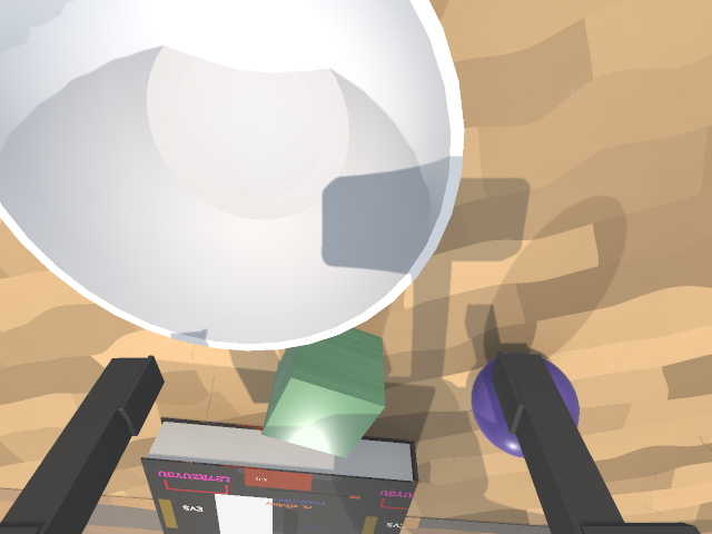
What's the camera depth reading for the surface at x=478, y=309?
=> I'd estimate 6.9 in.
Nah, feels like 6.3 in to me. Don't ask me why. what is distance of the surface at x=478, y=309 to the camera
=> Close to 6.9 in.
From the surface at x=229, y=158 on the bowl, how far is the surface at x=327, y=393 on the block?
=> 3.5 in or so.
